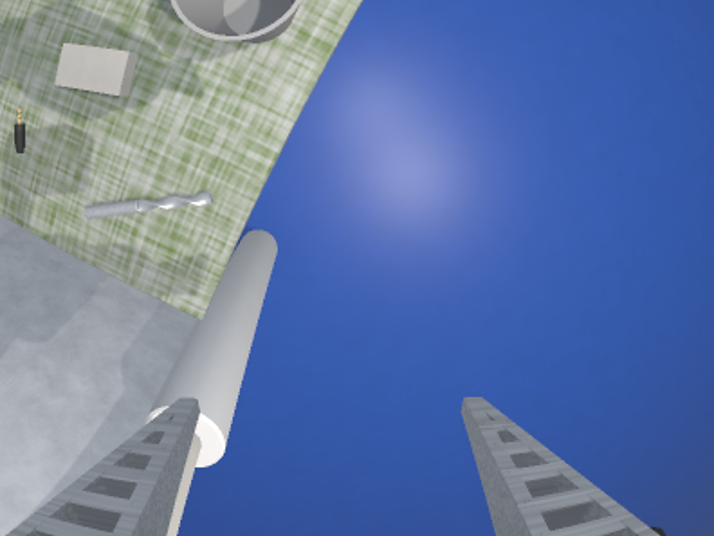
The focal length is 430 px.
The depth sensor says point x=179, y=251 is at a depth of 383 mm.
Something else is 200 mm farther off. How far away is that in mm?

583

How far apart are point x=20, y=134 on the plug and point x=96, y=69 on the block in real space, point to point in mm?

112

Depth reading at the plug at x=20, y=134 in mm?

315

